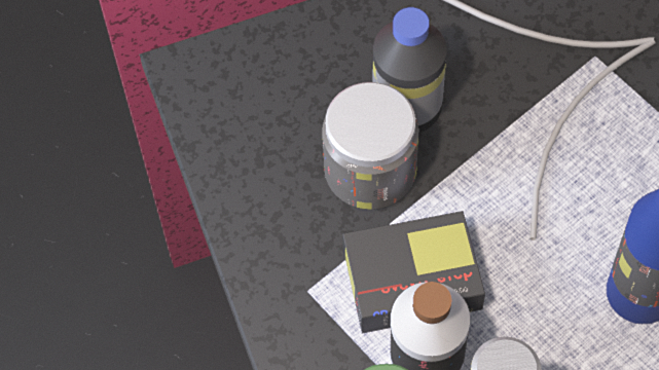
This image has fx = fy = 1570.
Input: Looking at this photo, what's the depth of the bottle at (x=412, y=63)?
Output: 1.3 m
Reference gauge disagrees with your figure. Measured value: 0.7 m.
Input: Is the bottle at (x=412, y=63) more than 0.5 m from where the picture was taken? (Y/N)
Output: Y
